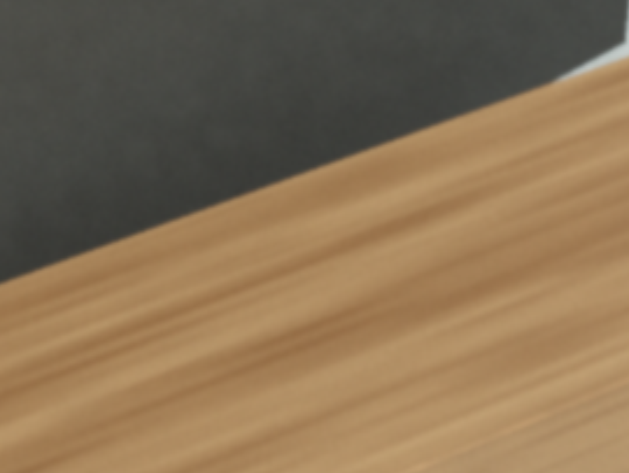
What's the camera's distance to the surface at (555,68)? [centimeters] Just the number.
49.6
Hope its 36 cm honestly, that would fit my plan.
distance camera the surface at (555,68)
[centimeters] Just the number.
49.6
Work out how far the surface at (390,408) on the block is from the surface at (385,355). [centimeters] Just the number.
1
